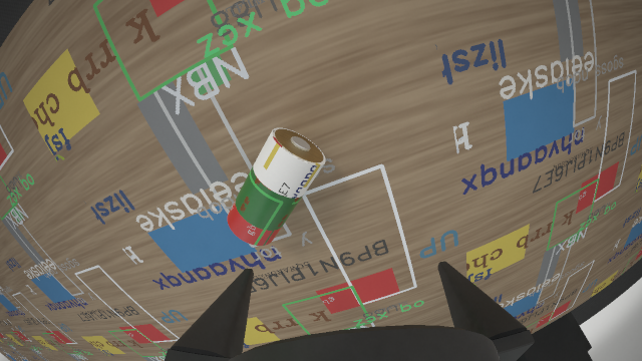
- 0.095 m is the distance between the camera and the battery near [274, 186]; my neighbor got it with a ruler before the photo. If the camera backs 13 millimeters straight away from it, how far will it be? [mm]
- 108 millimeters
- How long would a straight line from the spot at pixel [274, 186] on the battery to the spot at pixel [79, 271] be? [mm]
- Roughly 170 millimeters
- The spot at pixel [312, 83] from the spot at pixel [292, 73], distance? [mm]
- Roughly 8 millimeters
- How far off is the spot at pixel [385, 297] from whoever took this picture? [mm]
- Roughly 164 millimeters
